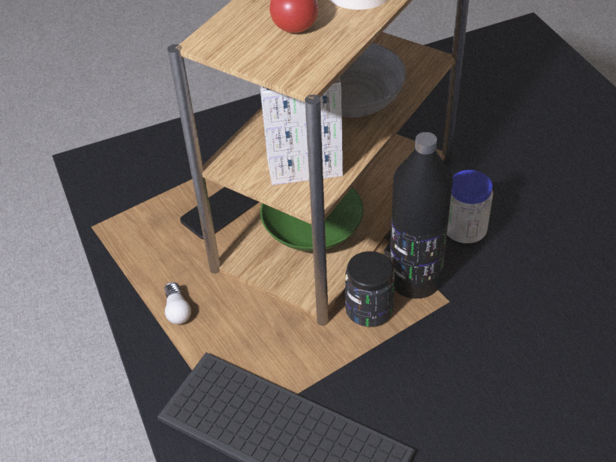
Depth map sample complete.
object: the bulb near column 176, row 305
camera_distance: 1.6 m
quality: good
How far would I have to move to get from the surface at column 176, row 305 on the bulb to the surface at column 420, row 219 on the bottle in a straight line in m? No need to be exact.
0.5 m
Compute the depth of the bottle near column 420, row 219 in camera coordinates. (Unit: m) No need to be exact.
1.5 m
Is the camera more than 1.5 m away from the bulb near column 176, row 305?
yes
